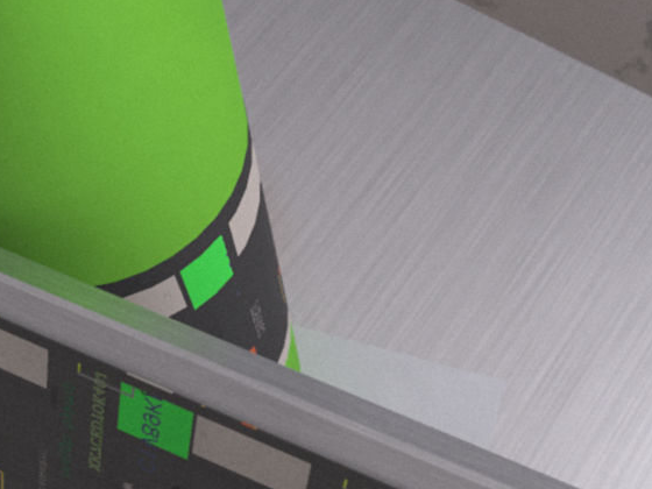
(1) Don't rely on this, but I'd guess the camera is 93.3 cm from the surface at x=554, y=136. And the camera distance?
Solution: The camera is 43 cm from the surface at x=554, y=136.
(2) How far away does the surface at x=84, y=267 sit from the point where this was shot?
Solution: Looks like 23.3 cm.
